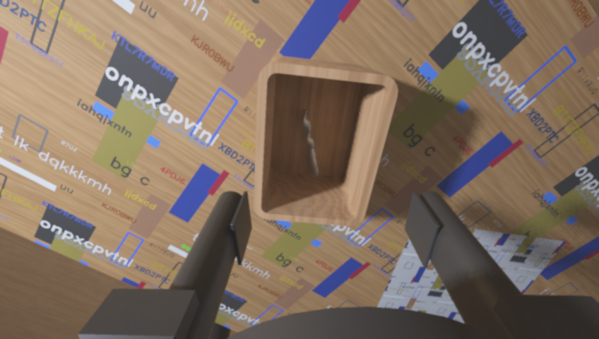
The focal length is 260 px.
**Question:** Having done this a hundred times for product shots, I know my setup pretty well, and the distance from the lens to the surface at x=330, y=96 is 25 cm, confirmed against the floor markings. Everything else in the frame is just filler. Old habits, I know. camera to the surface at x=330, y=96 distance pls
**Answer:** 25 cm

